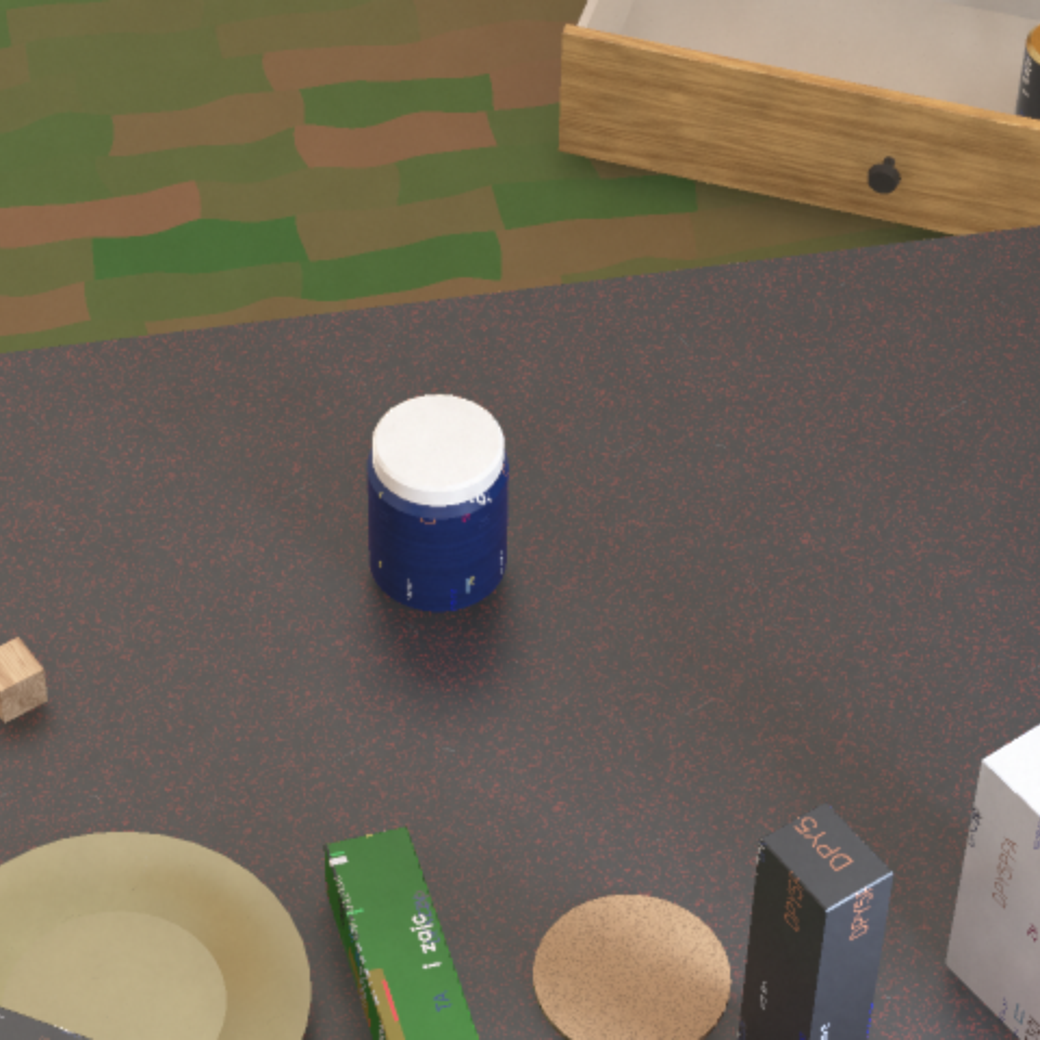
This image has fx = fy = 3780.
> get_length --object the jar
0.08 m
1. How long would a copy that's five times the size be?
0.4 m.
